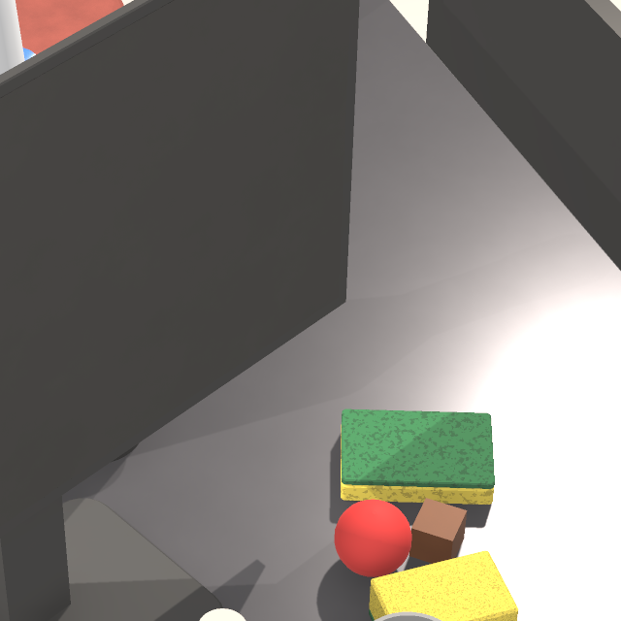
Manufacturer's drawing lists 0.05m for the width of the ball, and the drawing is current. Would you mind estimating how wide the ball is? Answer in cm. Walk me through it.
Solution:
Actual size ≈ 5.0 cm, as given
So the width is 5.0 cm.
